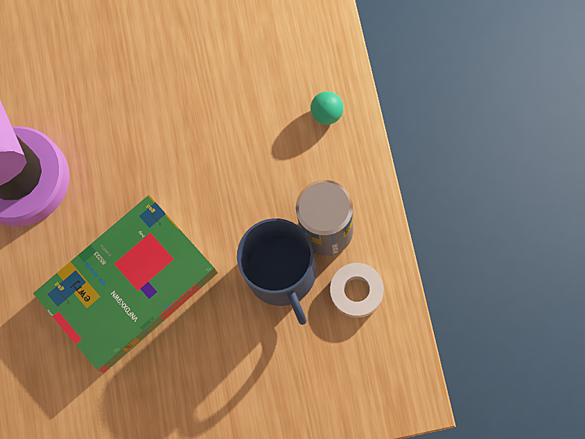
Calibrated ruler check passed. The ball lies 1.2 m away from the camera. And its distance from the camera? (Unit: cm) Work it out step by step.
Depth = 120.0 cm (given)
Answer: 120.0 cm
